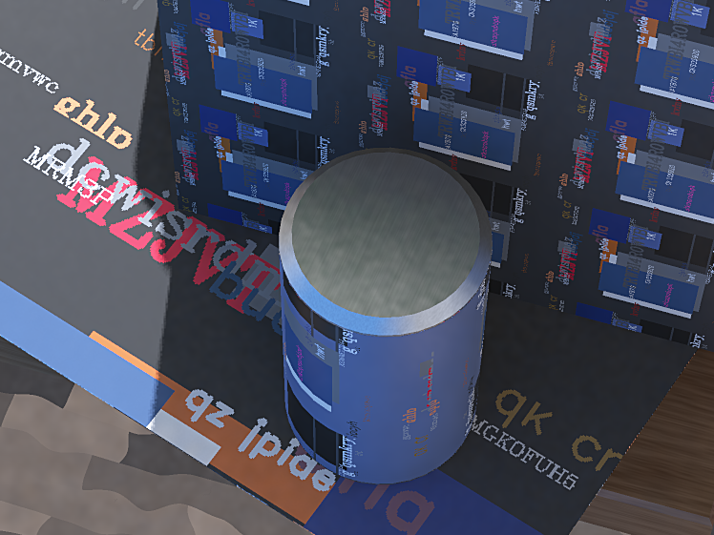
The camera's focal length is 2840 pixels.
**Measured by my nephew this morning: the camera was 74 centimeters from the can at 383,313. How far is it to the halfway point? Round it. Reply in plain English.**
Going by the figure you gave, it's 37 centimeters.

